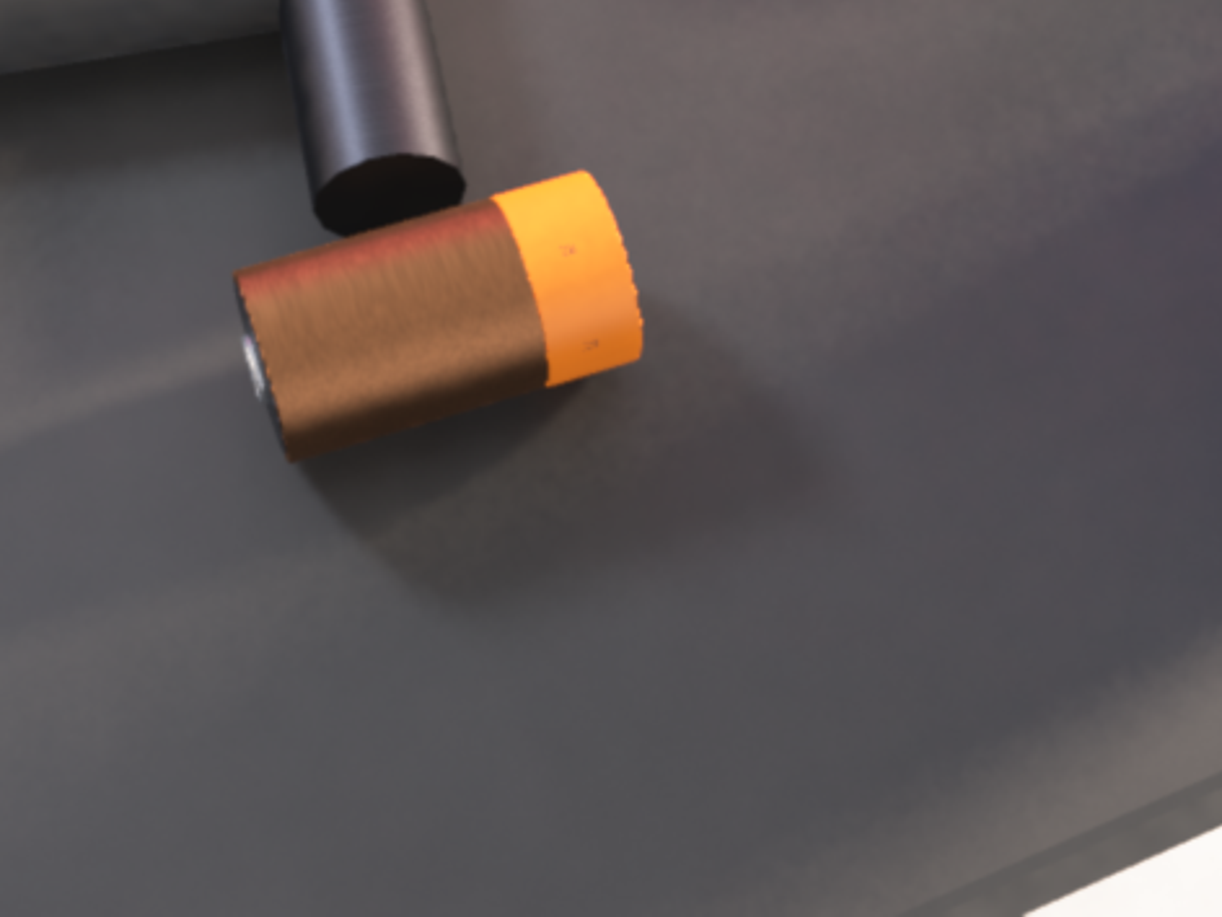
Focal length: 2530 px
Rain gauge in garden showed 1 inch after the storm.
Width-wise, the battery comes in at 1.3 inches.
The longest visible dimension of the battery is 2.5 inches.
